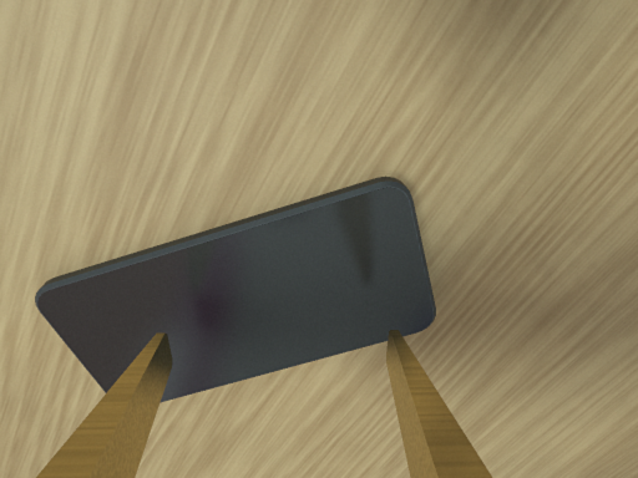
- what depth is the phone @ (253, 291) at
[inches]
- about 6.7 inches
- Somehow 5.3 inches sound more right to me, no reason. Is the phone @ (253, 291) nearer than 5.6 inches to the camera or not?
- no
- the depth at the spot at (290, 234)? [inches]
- about 6.2 inches
